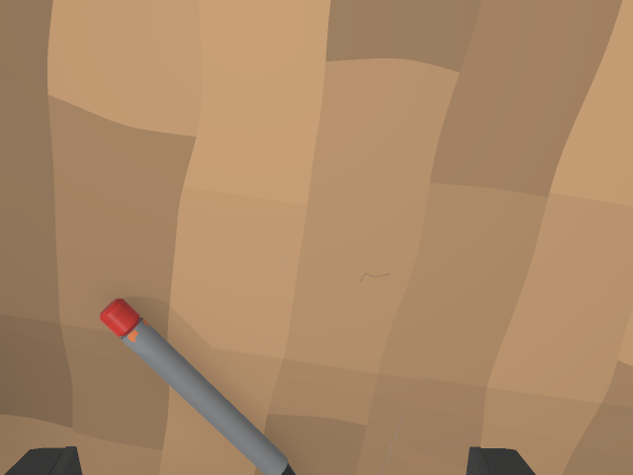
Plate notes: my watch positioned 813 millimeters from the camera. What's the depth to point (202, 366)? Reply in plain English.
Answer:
Relative to the camera, point (202, 366) sits at a depth of 165 millimeters.
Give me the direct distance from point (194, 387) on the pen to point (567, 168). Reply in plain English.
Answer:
The 3D distance between point (194, 387) on the pen and point (567, 168) comes to 115 millimeters.
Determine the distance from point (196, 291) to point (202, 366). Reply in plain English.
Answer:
A straight line from point (196, 291) to point (202, 366) would be 25 millimeters long.
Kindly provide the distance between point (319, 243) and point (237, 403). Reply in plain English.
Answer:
Taking depth into account, point (319, 243) and point (237, 403) are 58 millimeters apart.
